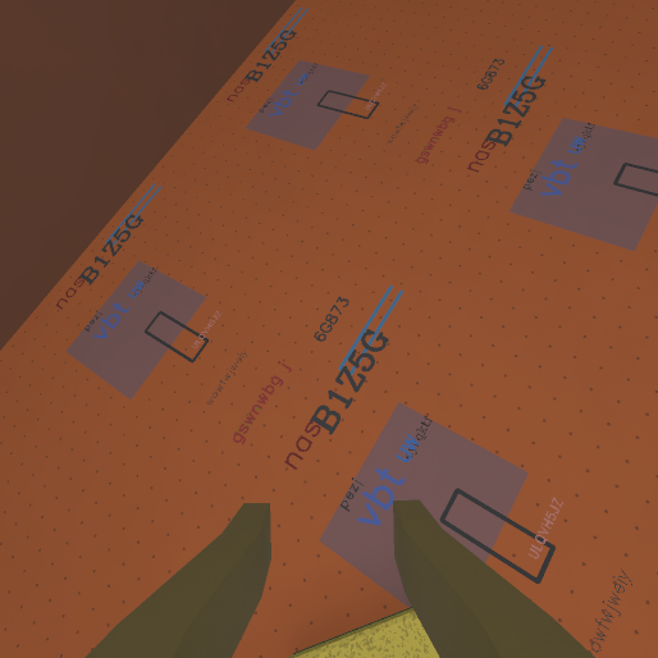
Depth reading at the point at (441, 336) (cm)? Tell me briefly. Maybe 29.9 centimetres.
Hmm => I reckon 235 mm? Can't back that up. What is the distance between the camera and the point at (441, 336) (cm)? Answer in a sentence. I'd estimate 29.9 centimetres.
